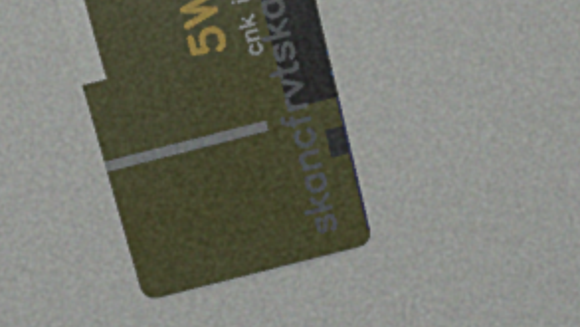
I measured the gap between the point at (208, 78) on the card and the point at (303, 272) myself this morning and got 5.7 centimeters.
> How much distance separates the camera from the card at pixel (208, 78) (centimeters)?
About 20 centimeters.
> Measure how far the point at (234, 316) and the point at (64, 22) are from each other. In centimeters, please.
About 8.8 centimeters.
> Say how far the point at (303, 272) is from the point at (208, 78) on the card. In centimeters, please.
5.7 centimeters.
